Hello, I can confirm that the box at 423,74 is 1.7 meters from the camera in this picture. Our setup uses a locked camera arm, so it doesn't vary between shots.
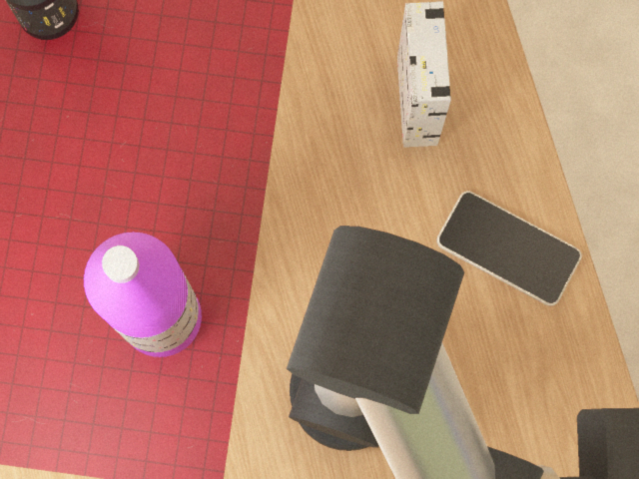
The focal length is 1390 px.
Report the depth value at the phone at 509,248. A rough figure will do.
That's 1.9 meters.
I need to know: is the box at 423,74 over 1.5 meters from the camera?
Yep.
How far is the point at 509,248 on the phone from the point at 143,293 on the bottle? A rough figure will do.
I get 0.6 meters.
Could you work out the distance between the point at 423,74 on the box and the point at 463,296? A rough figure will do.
It comes to 0.3 meters.
